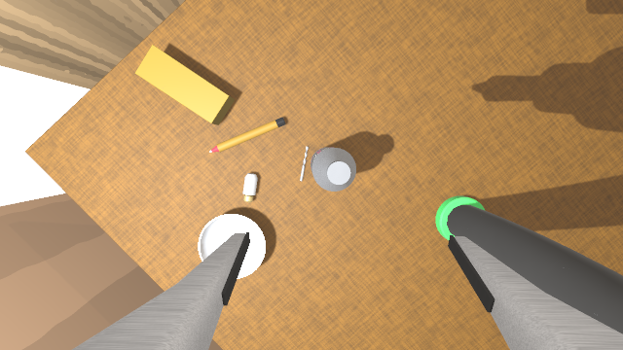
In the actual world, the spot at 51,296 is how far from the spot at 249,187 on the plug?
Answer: 46.9 cm
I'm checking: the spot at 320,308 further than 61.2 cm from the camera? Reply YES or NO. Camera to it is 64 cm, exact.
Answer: YES
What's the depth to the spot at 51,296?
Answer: 65.8 cm
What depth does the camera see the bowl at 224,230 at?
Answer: 61.4 cm
